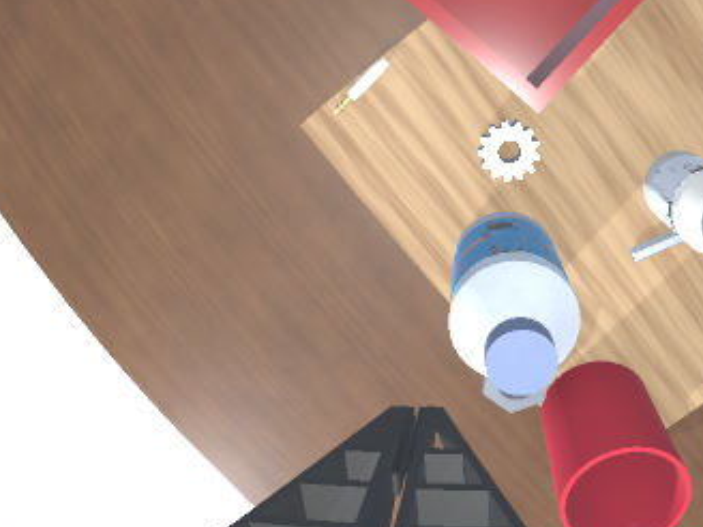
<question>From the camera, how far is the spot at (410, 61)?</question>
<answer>355mm</answer>
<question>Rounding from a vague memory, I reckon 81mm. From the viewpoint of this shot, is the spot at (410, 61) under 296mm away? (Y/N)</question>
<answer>N</answer>
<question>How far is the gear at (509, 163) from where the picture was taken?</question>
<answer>347mm</answer>
